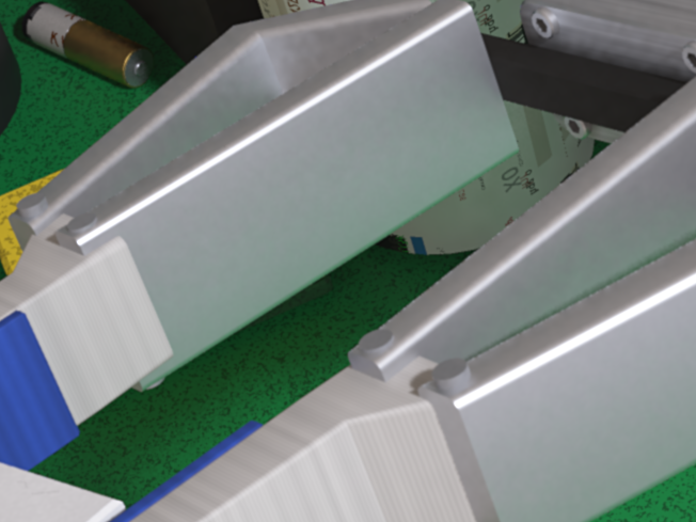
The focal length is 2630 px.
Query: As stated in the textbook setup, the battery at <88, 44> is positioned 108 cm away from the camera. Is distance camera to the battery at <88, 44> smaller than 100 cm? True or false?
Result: false
